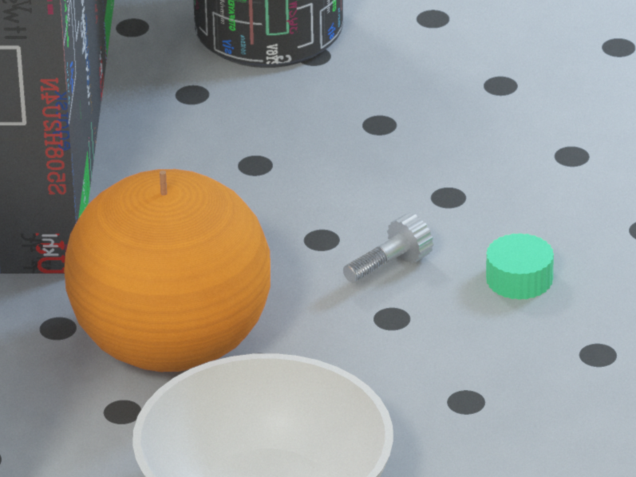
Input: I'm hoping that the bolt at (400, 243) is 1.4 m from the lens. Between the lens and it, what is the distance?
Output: 1.55 m
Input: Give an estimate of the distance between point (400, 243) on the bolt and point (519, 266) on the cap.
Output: 0.05 m
